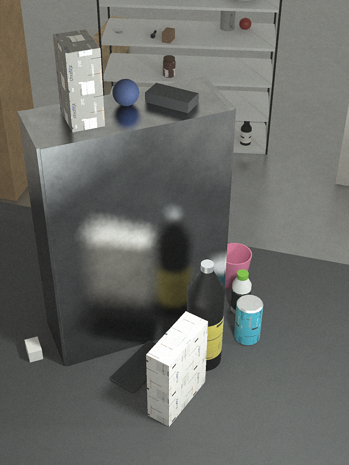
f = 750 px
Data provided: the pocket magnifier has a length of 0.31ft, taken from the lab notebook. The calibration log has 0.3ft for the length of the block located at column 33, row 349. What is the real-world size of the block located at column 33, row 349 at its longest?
0.3ft
